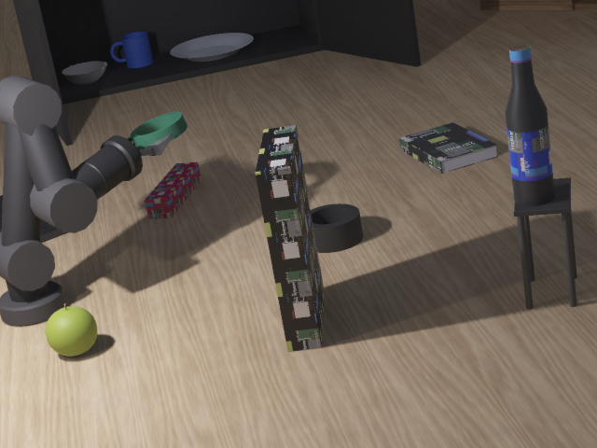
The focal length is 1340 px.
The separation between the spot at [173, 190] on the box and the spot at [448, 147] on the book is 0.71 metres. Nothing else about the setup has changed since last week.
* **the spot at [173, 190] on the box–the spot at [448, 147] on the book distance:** 0.71 metres
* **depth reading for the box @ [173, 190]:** 3.4 metres
